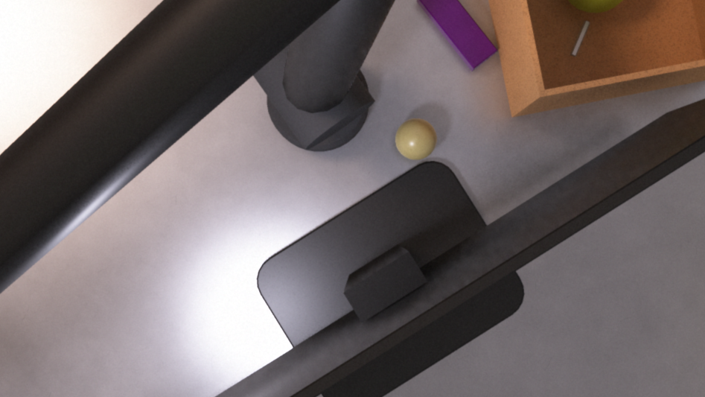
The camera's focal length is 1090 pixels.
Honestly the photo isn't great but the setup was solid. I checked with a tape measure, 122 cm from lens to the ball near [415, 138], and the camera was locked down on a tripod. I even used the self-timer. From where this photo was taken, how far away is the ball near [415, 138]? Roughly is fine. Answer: 122 cm.
